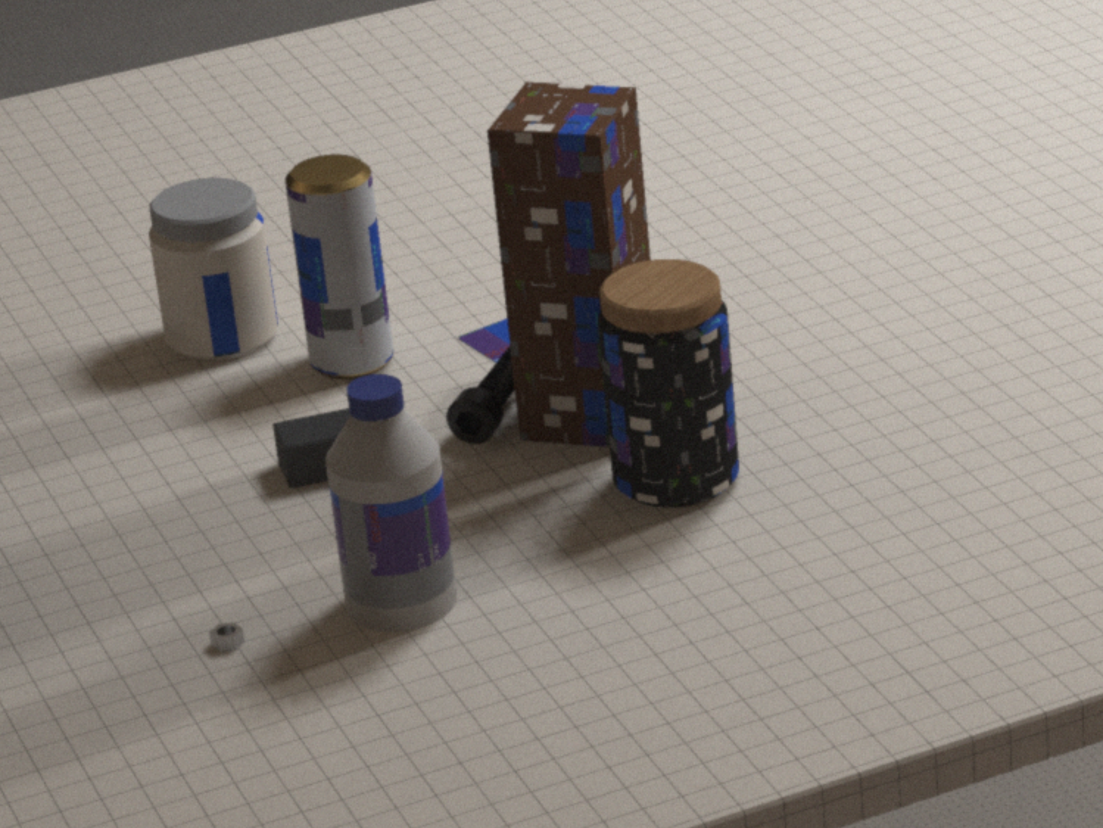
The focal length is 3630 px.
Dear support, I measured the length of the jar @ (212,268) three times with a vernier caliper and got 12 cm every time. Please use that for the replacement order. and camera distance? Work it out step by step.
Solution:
Real size ~ 12.0 cm, as given
Edges: (198, 180), (226, 358)
Size in pixels = sqrt((226 - 198)**2 + (358 - 180)**2) = 180 px
Depth = focal length * real size / size in pixels = 3630 * 12.0 / 180 = 242.0 cm
